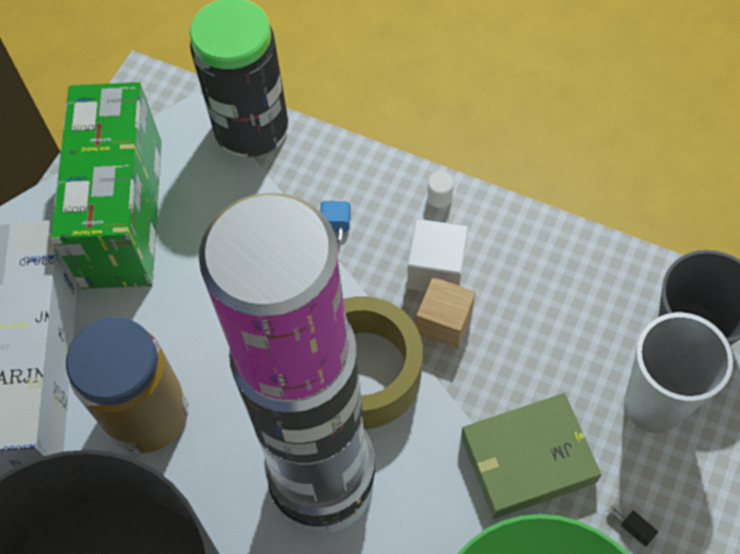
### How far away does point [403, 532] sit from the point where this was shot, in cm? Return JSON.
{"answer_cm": 83.8}

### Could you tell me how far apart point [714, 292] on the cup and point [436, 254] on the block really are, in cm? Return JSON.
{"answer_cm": 24.2}

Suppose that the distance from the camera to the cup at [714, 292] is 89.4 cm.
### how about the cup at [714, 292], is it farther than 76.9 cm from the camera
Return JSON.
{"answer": true}

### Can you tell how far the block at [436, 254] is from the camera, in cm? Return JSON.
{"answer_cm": 89.8}

